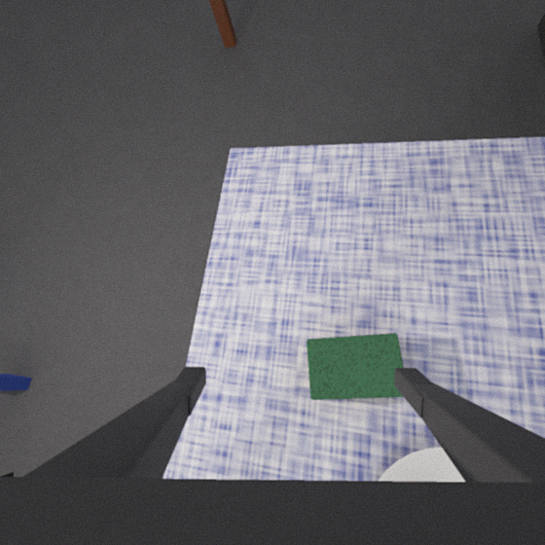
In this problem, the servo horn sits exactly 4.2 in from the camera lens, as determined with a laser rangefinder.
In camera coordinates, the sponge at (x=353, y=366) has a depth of 12.3 in.
